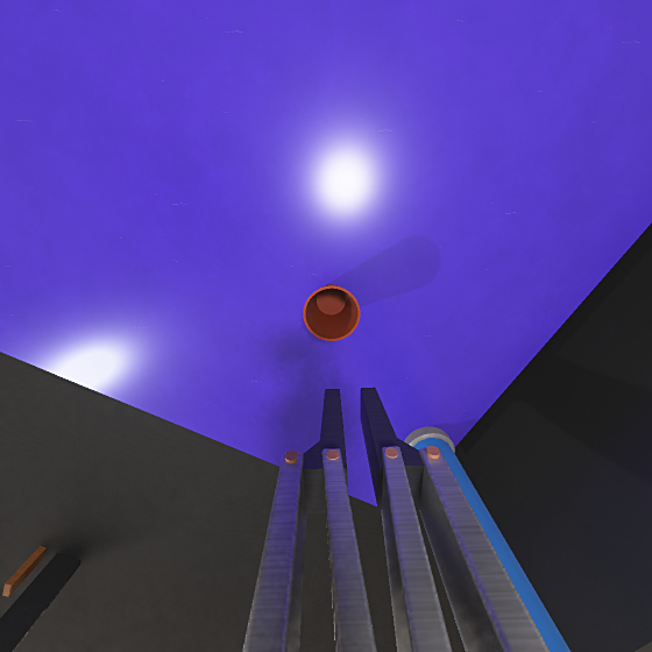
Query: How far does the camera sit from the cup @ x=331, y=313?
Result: 40.3 centimetres.
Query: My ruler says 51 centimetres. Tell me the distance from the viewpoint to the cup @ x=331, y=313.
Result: 51 centimetres.
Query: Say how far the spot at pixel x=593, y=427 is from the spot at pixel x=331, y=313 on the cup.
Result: 63.5 centimetres.
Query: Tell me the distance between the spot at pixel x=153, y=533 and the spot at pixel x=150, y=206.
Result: 308.5 centimetres.
